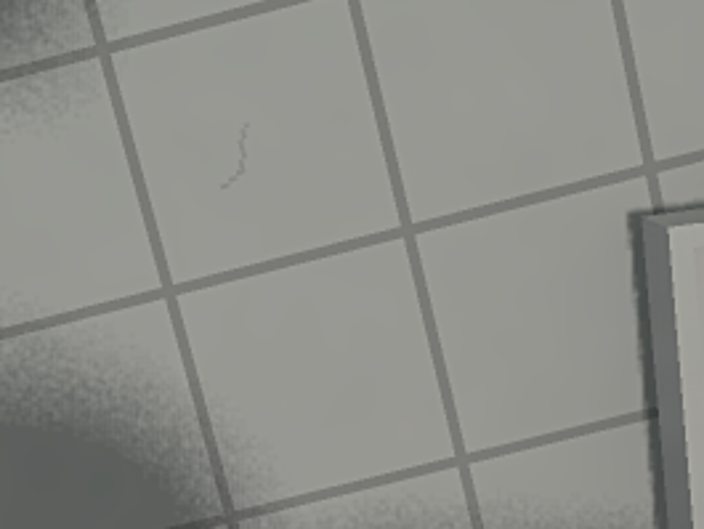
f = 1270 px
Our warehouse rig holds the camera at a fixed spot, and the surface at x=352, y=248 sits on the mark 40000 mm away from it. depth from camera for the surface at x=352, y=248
Roughly 199 mm. The 40000 mm figure must have the wrong number or unit.

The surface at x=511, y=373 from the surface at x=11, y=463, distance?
Approx. 81 mm.

